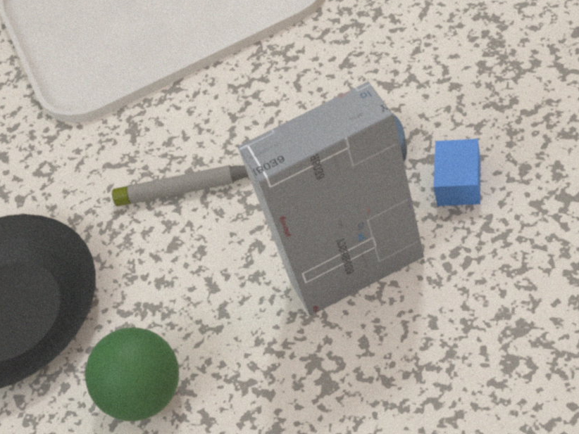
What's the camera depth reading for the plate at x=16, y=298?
~94 cm
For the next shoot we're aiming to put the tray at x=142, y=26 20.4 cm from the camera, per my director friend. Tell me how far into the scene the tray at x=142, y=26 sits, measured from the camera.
~109.7 cm
